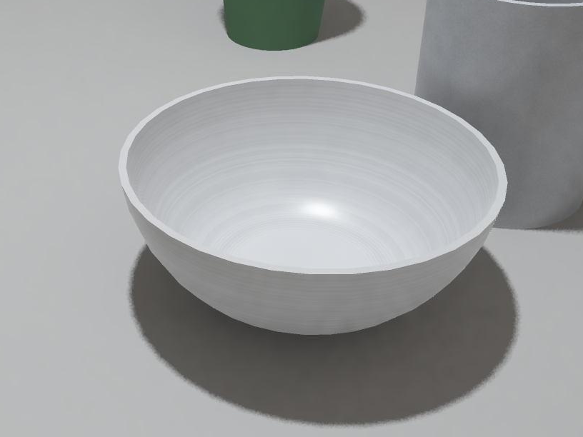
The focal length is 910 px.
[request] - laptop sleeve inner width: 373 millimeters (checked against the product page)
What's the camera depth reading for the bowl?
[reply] 411 millimeters
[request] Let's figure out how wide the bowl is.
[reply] 132 millimeters
